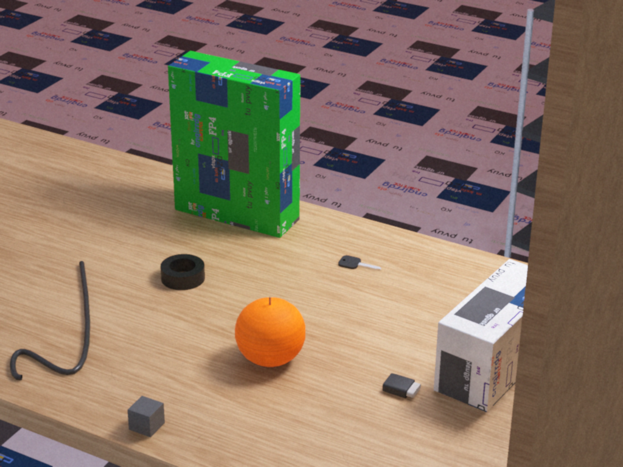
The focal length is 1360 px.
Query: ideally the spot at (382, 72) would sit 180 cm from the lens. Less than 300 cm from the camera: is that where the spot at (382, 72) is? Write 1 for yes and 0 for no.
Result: 0
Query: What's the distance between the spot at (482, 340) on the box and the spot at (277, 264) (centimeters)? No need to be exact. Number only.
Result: 37
